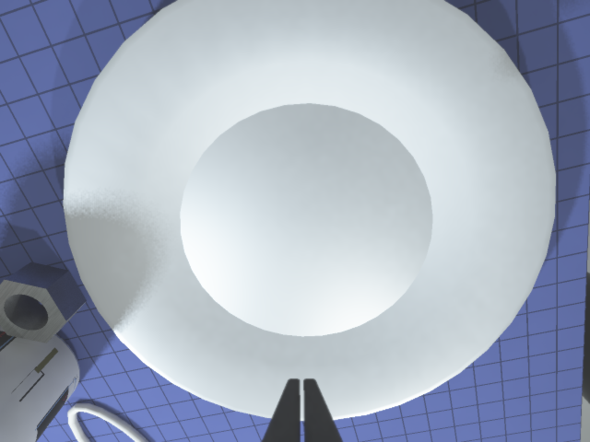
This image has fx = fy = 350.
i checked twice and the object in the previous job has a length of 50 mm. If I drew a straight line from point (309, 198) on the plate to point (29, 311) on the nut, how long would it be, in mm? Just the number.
182
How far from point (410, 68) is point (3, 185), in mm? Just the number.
218
